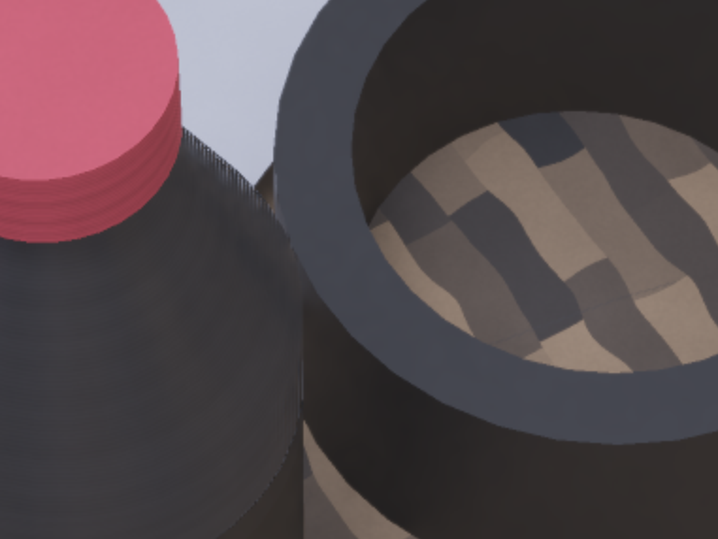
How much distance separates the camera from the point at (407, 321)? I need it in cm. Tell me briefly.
52 cm from the camera.

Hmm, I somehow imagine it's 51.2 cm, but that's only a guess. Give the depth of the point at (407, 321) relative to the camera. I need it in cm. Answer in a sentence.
It's roughly 52 cm from the lens.

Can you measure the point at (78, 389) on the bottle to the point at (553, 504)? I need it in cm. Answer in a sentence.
The distance is about 13.7 cm.

